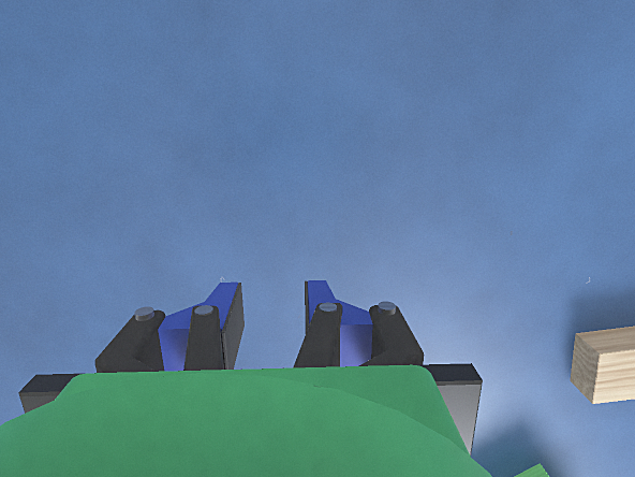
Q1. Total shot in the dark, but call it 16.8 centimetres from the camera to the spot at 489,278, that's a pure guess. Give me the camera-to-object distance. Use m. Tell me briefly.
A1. Depth: 0.202 m.

